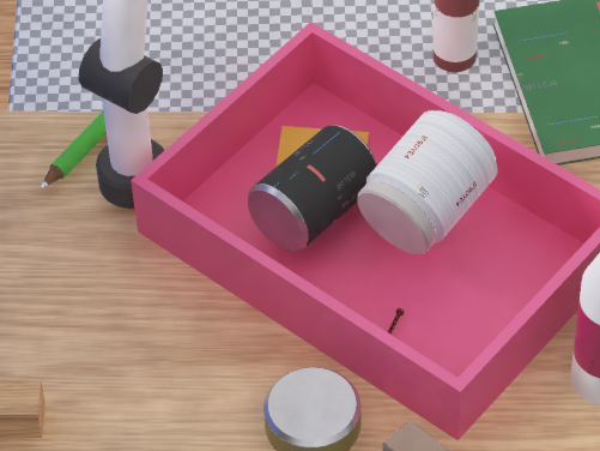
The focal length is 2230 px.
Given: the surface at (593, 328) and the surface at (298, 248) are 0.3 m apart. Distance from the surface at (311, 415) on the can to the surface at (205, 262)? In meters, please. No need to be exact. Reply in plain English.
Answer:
0.2 m
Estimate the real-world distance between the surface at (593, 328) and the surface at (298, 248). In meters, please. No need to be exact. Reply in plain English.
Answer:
0.3 m
